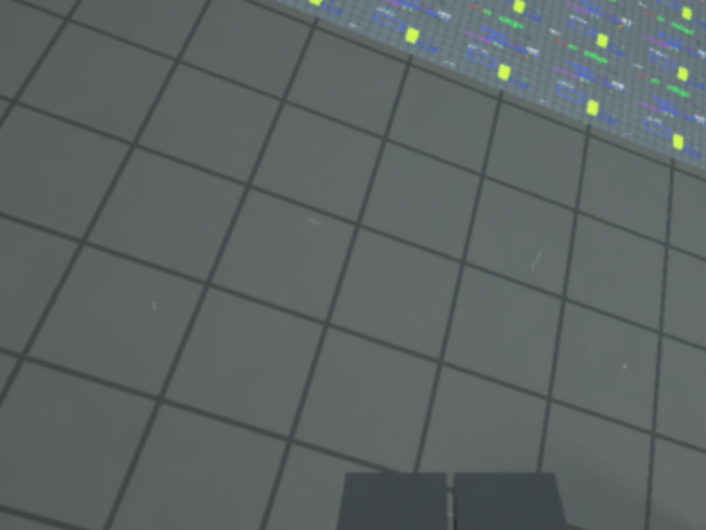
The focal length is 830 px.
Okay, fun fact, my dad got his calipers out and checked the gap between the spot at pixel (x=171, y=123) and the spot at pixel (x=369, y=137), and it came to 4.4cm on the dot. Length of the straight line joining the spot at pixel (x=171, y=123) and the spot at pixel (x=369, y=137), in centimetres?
4.4cm
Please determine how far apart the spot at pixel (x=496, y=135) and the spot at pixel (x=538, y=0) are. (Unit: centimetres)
113.9cm
